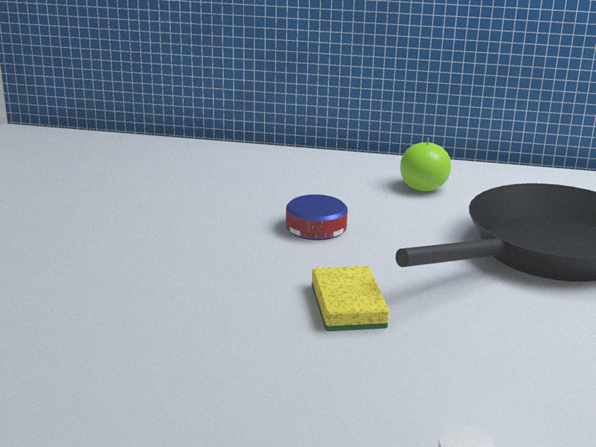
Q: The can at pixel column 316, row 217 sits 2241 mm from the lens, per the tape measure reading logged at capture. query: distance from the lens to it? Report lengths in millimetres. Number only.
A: 2241
